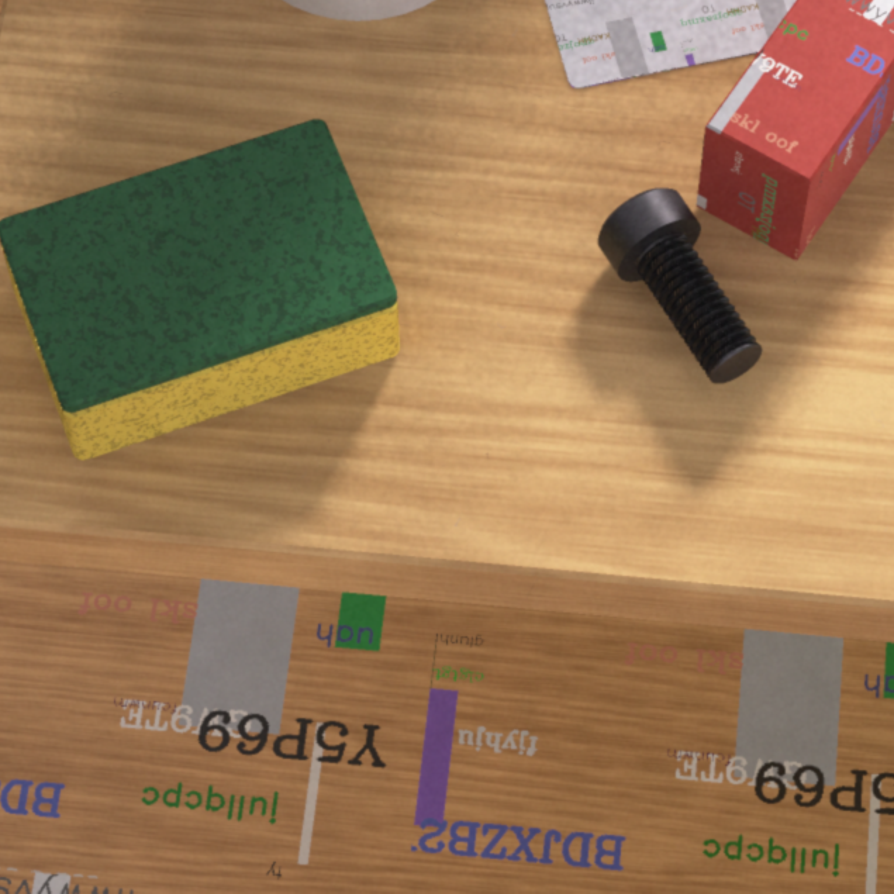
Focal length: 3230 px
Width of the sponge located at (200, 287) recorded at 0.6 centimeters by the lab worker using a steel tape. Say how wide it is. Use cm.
I think there's been a mix-up: it looks like 11 centimeters, not 0.6 centimeters.
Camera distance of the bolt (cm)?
~102 centimeters
